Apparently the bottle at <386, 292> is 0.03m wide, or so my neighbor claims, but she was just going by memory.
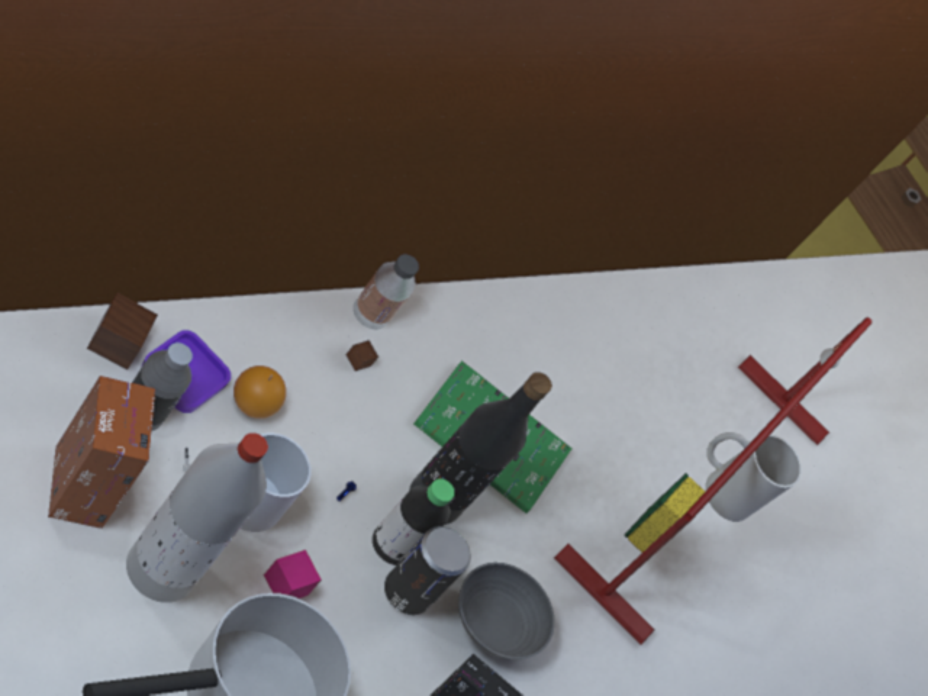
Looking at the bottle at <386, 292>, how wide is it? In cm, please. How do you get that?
Distance ≈ 309.5 cm
Edges: (371, 279), (402, 302)
Apparent span = √((402 - 371)² + (302 - 279)²) = 39 px
Focal length ≈ 2370 px
Real span = distance · apparent span / focal length = 309.5 · 39 / 2370 = 5.1 cm
